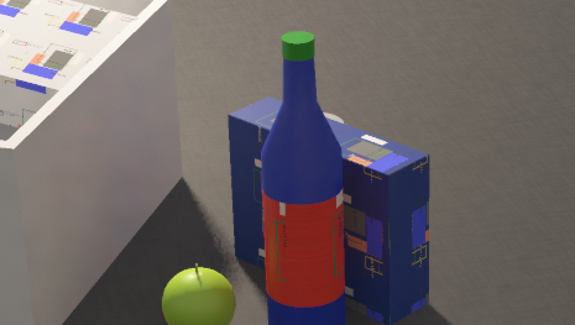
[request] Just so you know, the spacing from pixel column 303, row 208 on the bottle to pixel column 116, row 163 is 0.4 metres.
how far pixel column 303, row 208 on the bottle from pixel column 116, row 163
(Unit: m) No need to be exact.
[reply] No need to estimate: it's 0.4 metres.
